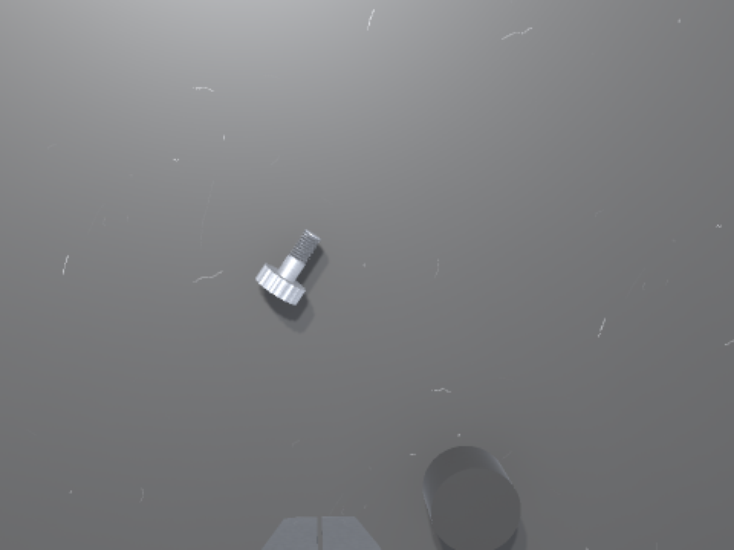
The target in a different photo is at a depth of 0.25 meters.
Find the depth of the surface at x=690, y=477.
Approximately 0.365 meters
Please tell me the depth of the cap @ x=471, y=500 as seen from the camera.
Approximately 0.334 meters
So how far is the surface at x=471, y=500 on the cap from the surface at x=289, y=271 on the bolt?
Approximately 0.114 meters
